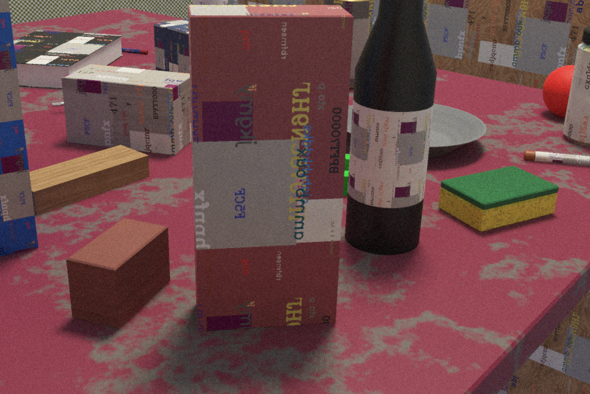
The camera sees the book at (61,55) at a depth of 1017mm.
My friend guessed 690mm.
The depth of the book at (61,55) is 1017mm.
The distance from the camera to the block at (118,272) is 467mm.
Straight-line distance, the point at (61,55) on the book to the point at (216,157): 664mm.
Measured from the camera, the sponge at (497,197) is 625mm away.
